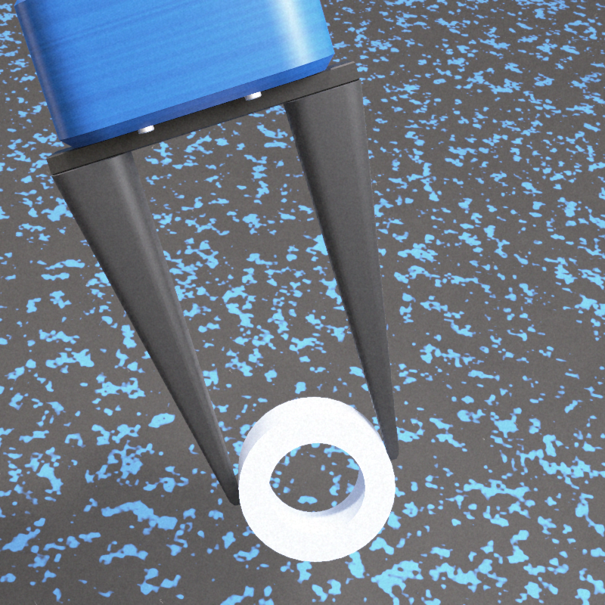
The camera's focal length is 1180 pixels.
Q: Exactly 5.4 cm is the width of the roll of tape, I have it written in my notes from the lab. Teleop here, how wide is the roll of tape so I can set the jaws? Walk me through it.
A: True size = 5.4 cm (from the question)
No estimate is needed, so the answer is 5.4 cm.
